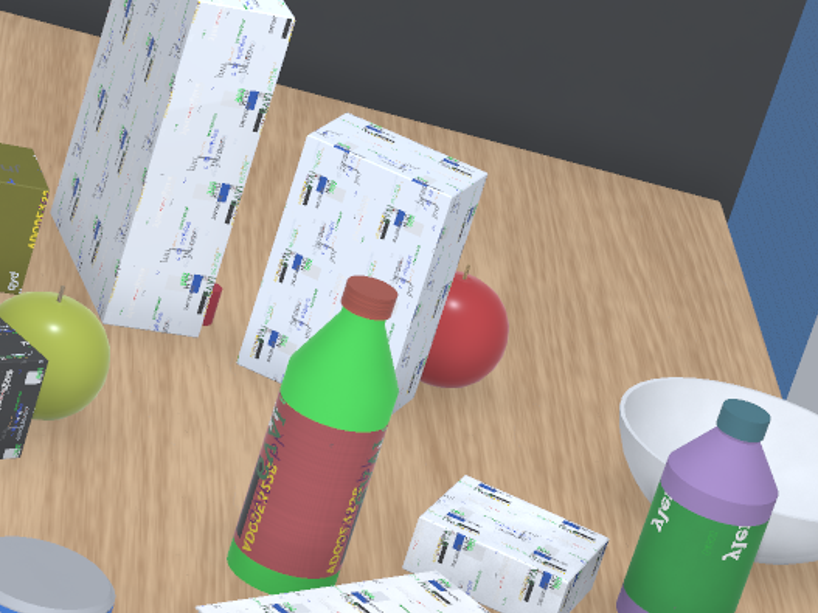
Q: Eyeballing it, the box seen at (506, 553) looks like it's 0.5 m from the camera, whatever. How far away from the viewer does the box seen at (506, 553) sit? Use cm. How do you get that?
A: True size ≈ 11.0 cm
Edges: (421, 516), (589, 590)
Apparent size = √((589 - 421)² + (590 - 516)²) = 184 px
Focal length ≈ 4110 px
Distance from the camera = focal length × true size / apparent size = 4110 × 11.0 / 184 = 245.7 cm
